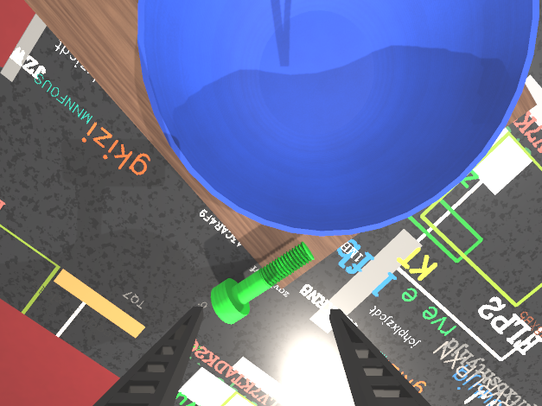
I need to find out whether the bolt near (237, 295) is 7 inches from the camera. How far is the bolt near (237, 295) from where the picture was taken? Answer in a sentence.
It's roughly 8 inches from the lens.
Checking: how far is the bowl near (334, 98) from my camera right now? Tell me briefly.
Depth: 7.4 inches.
